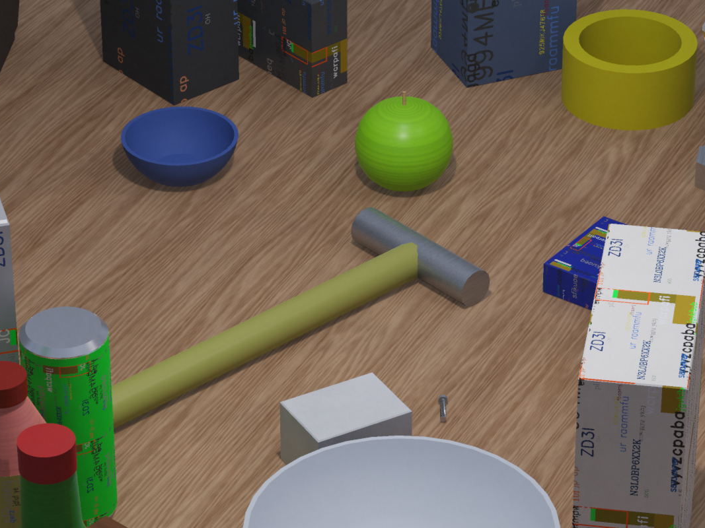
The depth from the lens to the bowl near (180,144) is 2.35 m.
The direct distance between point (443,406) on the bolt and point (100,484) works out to 0.24 m.
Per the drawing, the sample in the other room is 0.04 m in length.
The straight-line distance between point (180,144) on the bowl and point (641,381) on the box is 0.67 m.
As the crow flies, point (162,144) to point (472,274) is 0.3 m.
